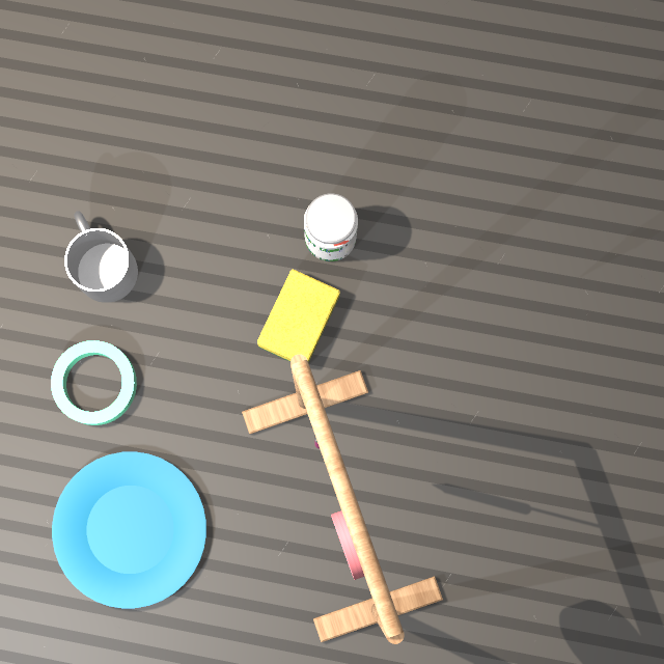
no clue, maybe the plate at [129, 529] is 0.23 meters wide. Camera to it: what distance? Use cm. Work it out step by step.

True size ≈ 19.4 cm
Edges: (52, 529), (205, 529)
Size in the image = 205 - 52 = 153 px
Focal length ≈ 1340 px
Depth = focal length * true size / size in the image = 1340 * 19.4 / 153 = 169.9 cm
